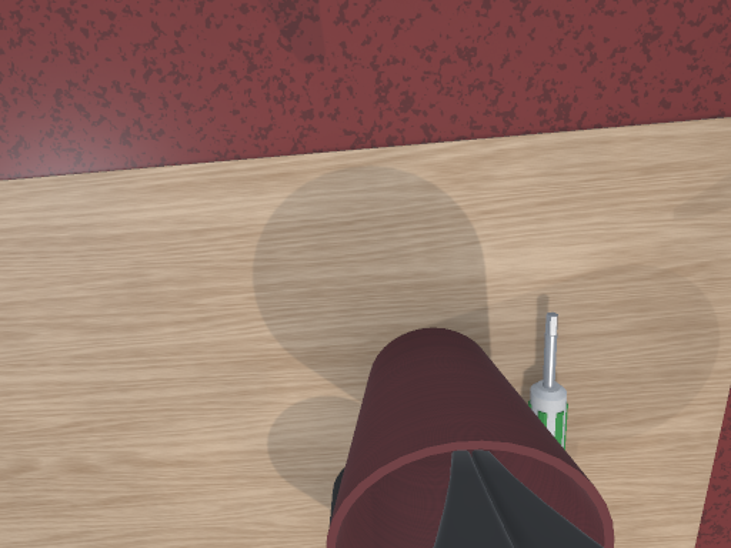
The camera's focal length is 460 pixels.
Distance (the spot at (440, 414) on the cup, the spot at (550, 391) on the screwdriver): 4 in
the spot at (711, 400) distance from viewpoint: 9.5 in
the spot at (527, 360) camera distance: 9.2 in
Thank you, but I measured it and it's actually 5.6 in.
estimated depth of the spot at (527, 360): 5.6 in
